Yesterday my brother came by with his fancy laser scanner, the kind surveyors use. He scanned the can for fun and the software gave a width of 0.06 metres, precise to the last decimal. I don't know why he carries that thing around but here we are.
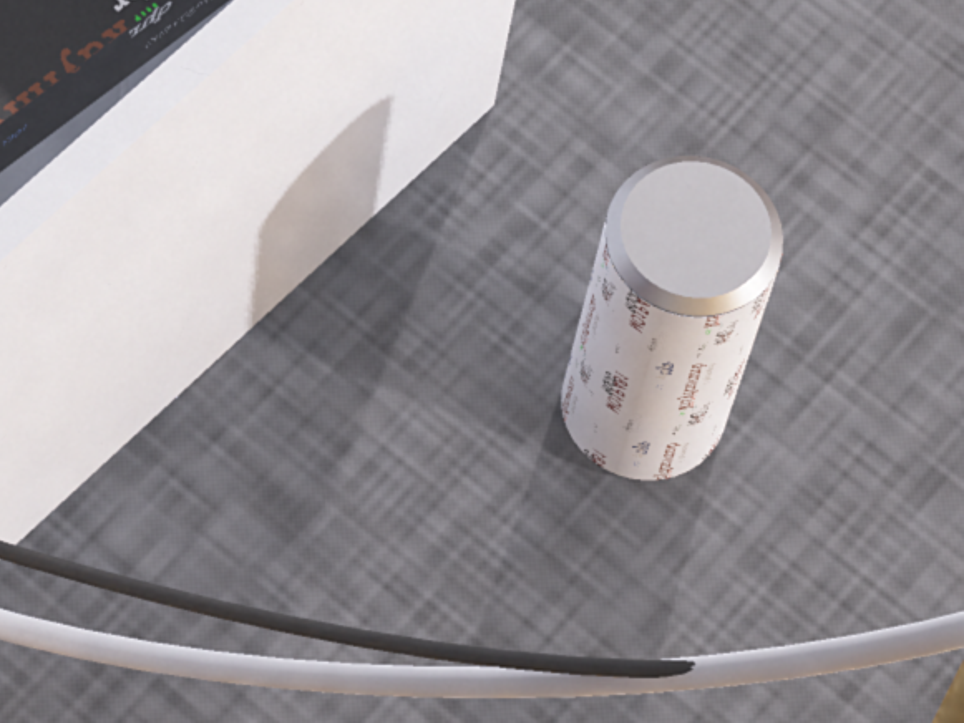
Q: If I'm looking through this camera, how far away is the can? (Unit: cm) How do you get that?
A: Real size = 6.0 cm, as given
Edges: (585, 296), (752, 340)
Apparent size = √((752 - 585)² + (340 - 296)²) = 173 px
Focal length ≈ 4850 px
Depth = focal length × real size / apparent size = 4850 × 6.0 / 173 = 168.2 cm
